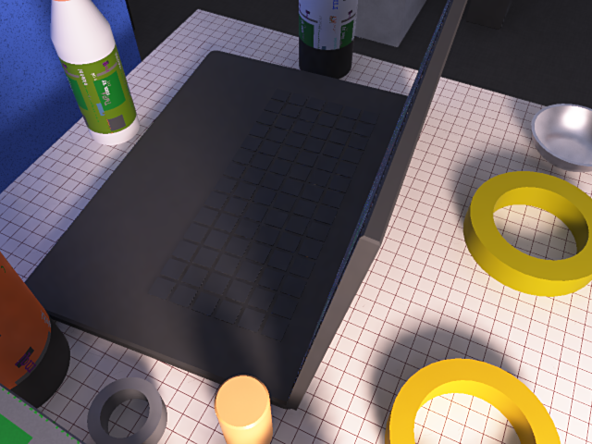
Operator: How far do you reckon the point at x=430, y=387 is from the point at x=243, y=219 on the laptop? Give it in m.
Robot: 0.202
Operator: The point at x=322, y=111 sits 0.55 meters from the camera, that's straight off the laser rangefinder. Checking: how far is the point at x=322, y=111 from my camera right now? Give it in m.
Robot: 0.55
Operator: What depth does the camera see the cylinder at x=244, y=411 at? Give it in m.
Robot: 0.315
